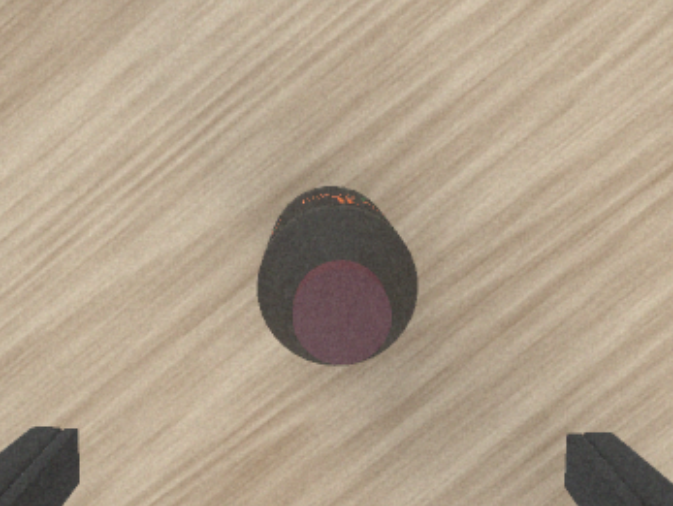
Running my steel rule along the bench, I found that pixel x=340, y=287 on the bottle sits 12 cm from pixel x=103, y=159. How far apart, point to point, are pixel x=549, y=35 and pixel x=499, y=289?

The 3D distance between pixel x=549, y=35 and pixel x=499, y=289 comes to 8.7 cm.

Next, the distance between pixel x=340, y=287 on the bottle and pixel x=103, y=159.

In the real scene, pixel x=340, y=287 on the bottle and pixel x=103, y=159 are separated by 12 cm, point to point.

